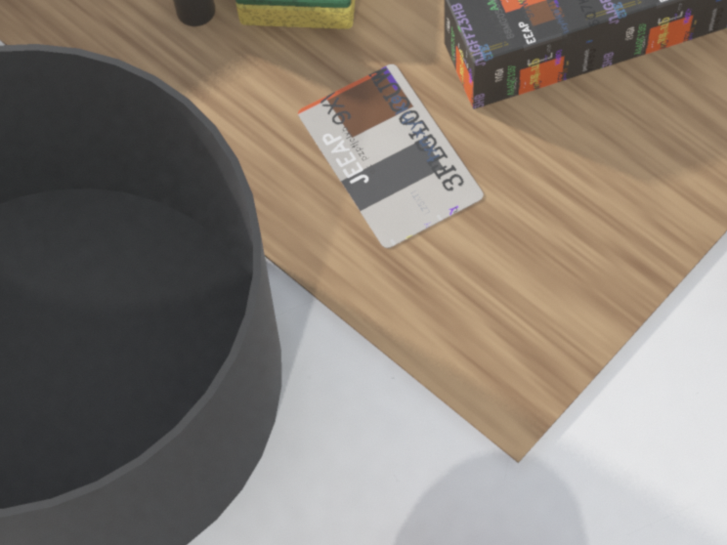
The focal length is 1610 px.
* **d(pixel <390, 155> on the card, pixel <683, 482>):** 20.5 centimetres
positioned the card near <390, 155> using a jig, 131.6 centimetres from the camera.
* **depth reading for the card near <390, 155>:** 131.6 centimetres
